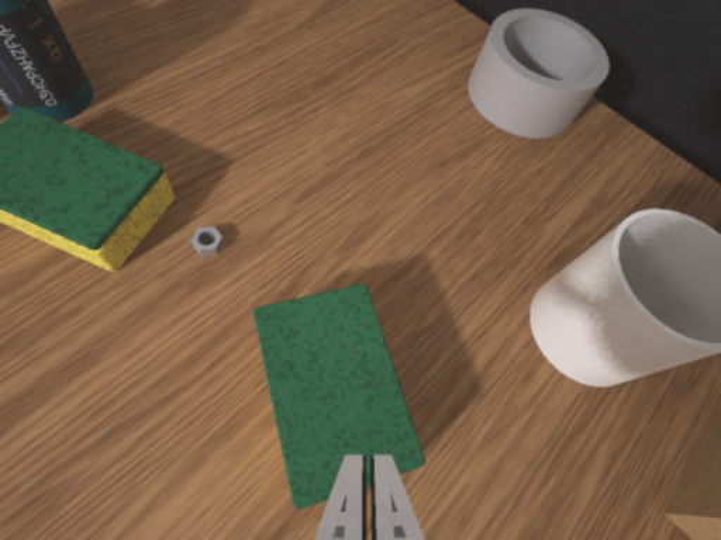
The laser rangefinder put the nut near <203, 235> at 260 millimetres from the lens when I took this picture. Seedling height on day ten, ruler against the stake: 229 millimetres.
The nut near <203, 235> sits 260 millimetres from the camera.
